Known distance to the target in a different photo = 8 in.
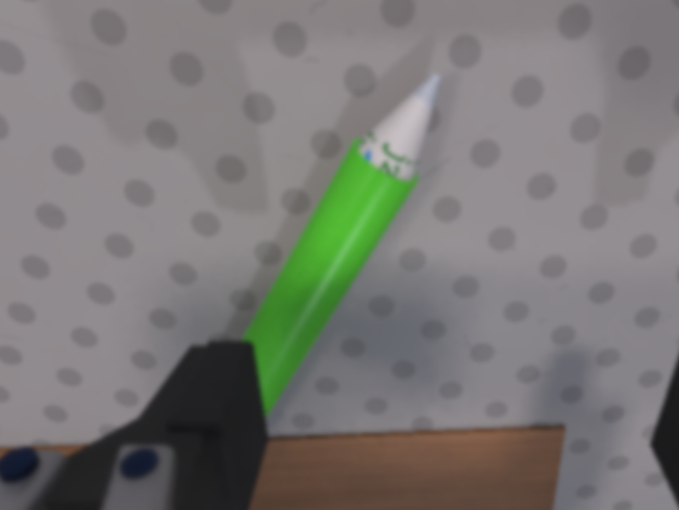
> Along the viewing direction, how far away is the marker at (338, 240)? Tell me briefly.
It's roughly 4.5 in from the lens.
